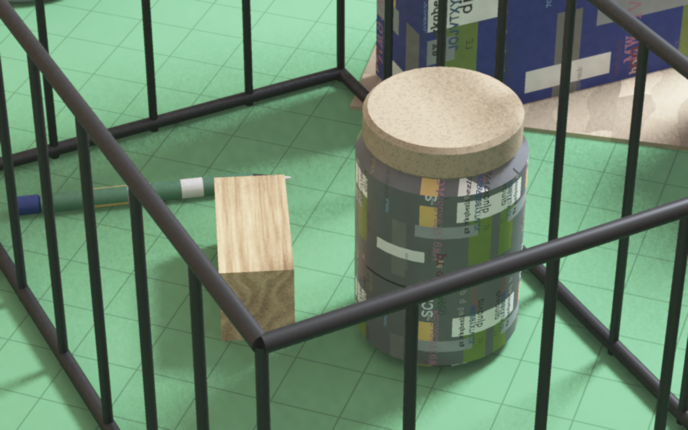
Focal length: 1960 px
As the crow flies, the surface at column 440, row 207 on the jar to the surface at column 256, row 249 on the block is 10 cm.
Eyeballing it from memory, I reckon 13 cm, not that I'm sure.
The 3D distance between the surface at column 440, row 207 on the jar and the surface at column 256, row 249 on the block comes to 10 cm.
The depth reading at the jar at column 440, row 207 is 78 cm.
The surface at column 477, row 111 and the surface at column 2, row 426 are 23 cm apart.
